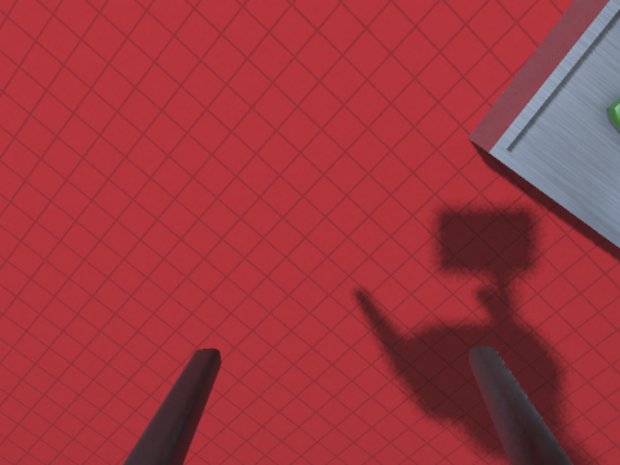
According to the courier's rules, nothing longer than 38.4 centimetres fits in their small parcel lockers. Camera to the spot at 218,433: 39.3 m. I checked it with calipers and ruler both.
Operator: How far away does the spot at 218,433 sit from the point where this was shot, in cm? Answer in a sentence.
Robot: It looks closer to 39.3 centimetres, so I'd double-check that 39.3 m.
